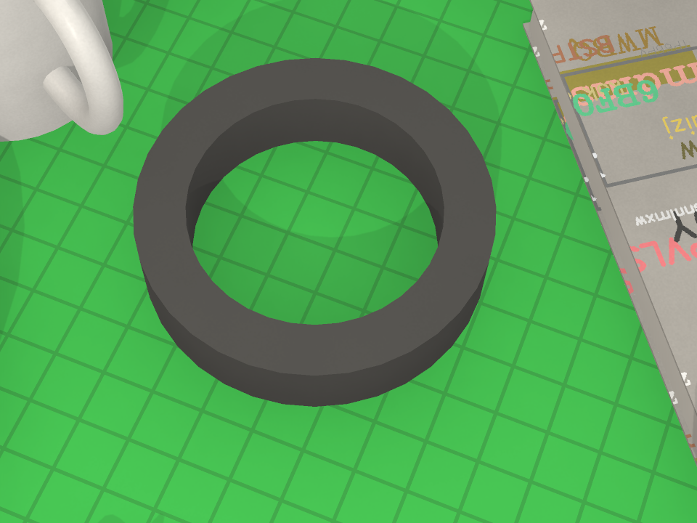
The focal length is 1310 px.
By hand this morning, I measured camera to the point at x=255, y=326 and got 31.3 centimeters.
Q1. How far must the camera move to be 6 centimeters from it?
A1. That would be 25.3 centimeters.

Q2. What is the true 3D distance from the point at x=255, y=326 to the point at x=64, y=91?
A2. 8.3 centimeters

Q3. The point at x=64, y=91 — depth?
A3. Depth: 34 centimeters.

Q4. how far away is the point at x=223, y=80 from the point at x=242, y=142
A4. I get 1.7 centimeters.

